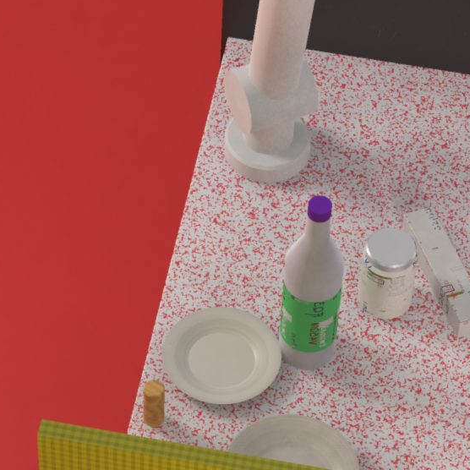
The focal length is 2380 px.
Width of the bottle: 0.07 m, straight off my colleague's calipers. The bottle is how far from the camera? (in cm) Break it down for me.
Actual size = 7.0 cm (given)
Edges: (283, 280), (341, 285)
Size in pixels = √((341 - 283)² + (285 - 280)²) = 58 px
Distance = focal length × actual size / size in pixels = 2380 × 7.0 / 58 = 287.2 cm
